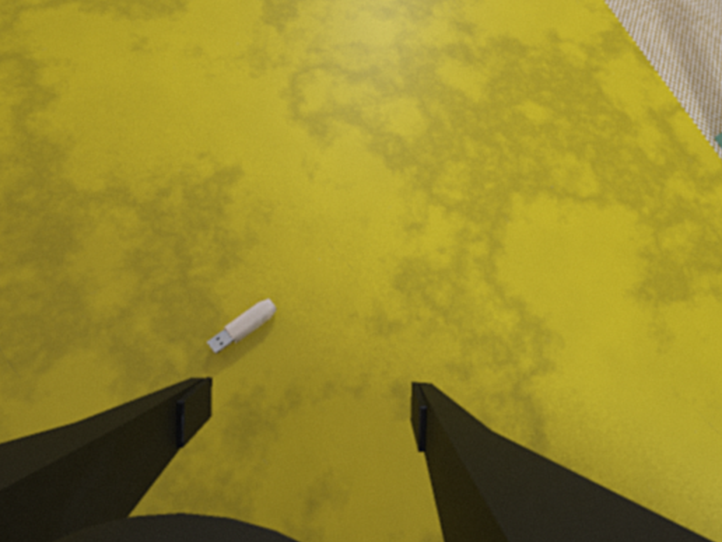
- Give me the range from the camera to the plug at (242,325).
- ~10.1in
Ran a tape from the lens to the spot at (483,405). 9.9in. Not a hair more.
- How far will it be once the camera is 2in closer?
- 7.9in
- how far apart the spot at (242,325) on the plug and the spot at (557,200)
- ~9.2in
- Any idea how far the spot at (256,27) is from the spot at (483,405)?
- ~12.4in
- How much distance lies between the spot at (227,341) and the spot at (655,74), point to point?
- ~16.6in
